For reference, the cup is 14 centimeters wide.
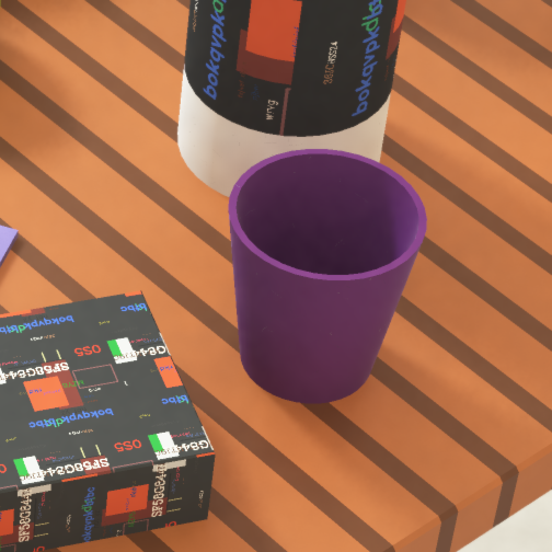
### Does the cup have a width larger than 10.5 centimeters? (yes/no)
yes

